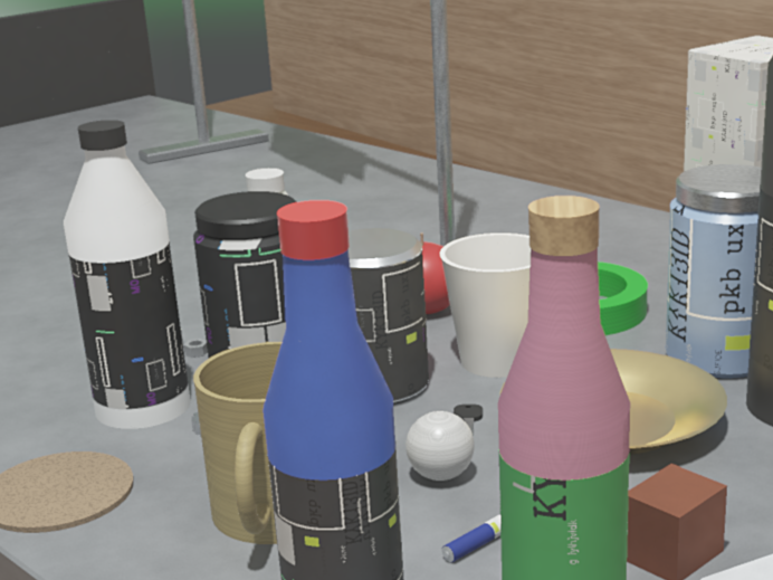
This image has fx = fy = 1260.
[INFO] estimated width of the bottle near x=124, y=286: 65 mm
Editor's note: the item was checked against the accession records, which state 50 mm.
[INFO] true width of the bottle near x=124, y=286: 50 mm
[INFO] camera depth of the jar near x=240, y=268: 691 mm
